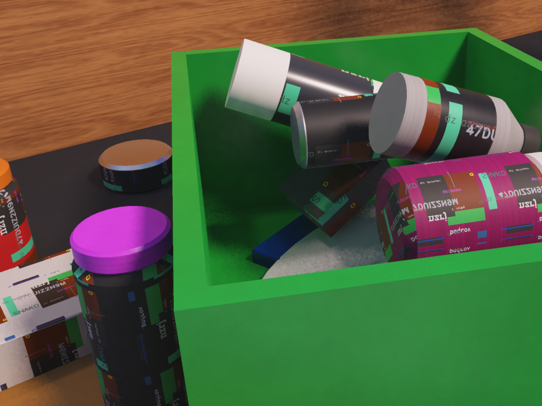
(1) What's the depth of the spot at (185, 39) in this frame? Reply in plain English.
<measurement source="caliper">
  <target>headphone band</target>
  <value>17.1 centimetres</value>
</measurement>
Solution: The depth of the spot at (185, 39) is 89.6 centimetres.
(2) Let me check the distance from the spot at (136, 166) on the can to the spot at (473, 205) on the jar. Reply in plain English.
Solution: The 3D distance between the spot at (136, 166) on the can and the spot at (473, 205) on the jar comes to 43.7 centimetres.
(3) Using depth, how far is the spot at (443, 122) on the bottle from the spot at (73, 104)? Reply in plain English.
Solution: Measured point to point, the spot at (443, 122) on the bottle and the spot at (73, 104) are 58.1 centimetres apart.
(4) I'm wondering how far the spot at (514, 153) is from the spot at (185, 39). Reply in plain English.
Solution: The direct distance between the spot at (185, 39) and the spot at (514, 153) works out to 60.4 centimetres.
